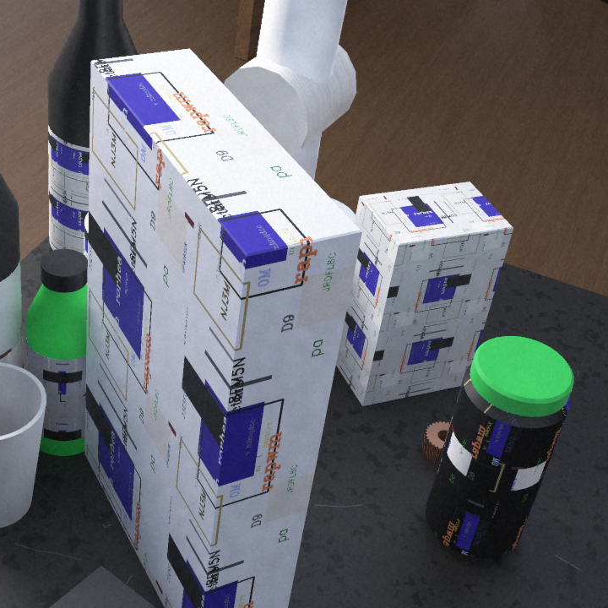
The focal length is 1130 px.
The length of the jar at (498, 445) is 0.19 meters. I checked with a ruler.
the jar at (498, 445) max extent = 0.19 meters.
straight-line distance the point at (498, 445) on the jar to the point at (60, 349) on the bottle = 0.35 meters.
